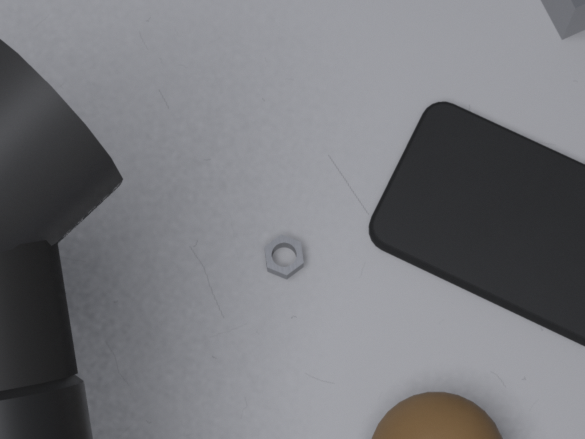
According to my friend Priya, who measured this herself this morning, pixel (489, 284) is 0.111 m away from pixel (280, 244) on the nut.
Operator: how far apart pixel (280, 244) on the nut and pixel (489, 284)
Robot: 0.111 m
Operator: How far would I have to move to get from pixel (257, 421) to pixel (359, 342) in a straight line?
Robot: 0.067 m
